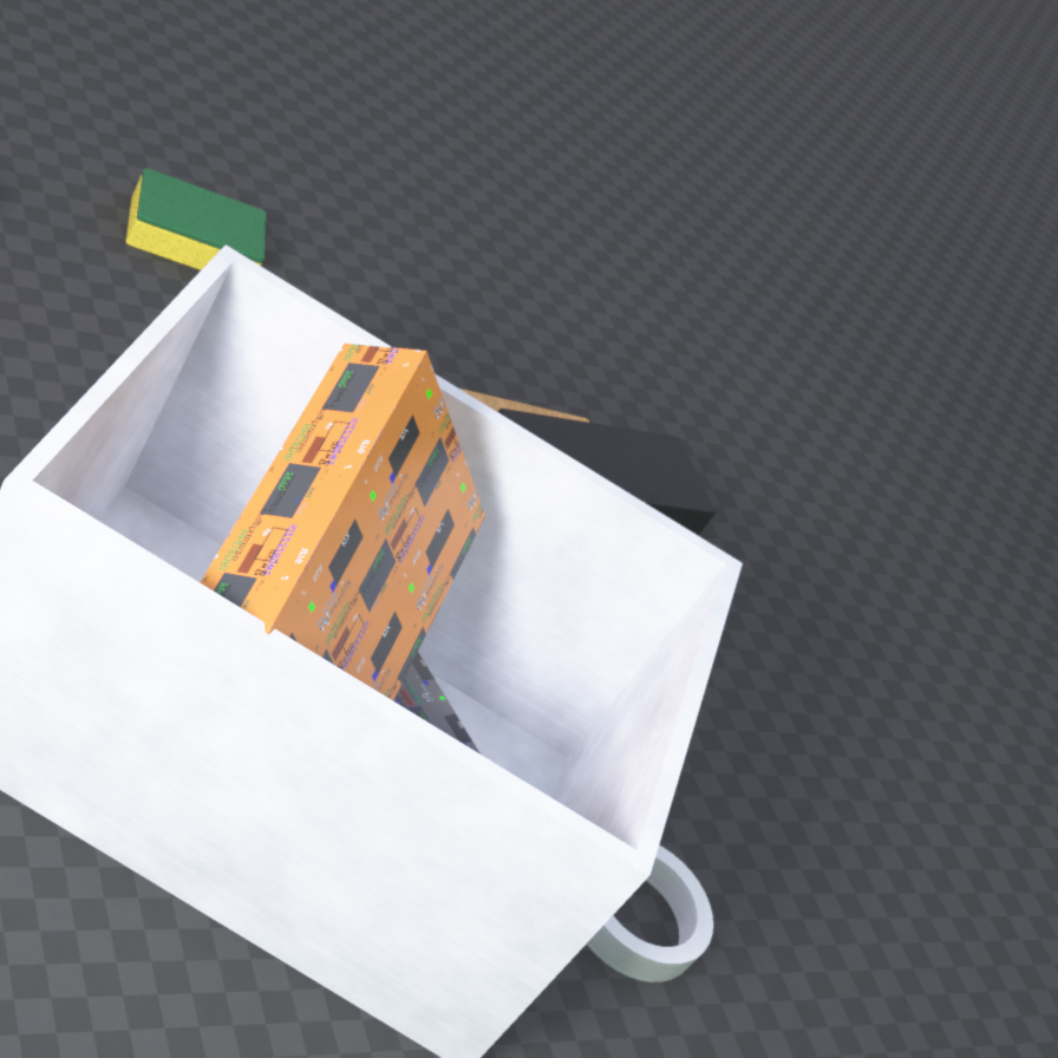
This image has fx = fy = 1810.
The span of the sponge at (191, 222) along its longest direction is 11.7 cm.
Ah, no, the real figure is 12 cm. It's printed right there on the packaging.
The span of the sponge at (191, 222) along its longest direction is 12 cm.
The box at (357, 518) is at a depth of 105.6 cm.
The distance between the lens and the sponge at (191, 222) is 156.6 cm.
